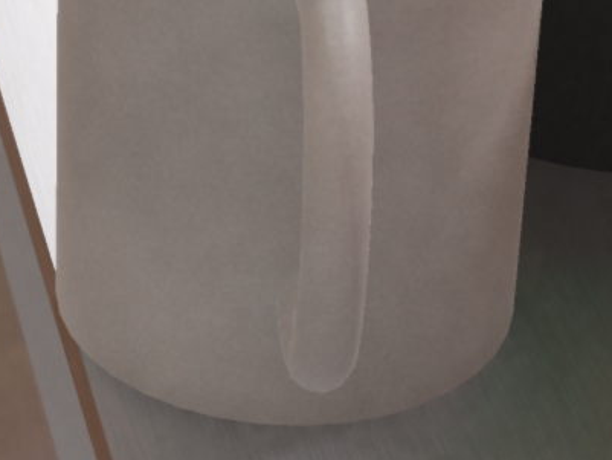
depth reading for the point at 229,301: 51.2 cm
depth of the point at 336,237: 46.2 cm
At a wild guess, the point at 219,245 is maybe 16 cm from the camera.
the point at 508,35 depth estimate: 50.5 cm
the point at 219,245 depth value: 50.7 cm
